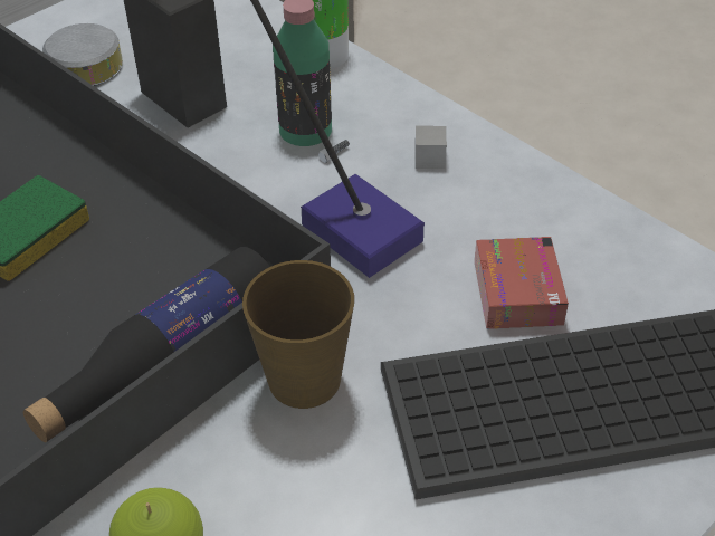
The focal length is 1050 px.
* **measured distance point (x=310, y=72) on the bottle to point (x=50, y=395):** 42 centimetres
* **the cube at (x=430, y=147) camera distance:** 106 centimetres
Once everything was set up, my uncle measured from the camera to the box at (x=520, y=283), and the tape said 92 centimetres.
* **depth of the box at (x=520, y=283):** 92 centimetres
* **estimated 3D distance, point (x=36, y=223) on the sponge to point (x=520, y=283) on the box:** 45 centimetres
